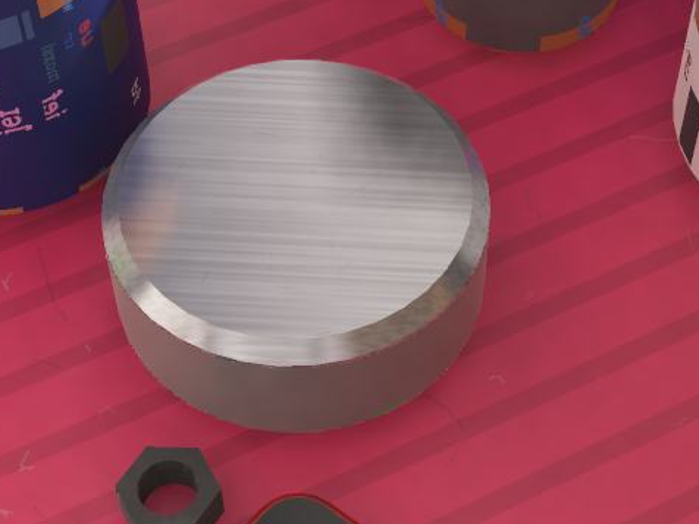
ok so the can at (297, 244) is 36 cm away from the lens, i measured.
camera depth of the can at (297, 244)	36 cm
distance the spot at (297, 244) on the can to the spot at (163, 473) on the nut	6 cm
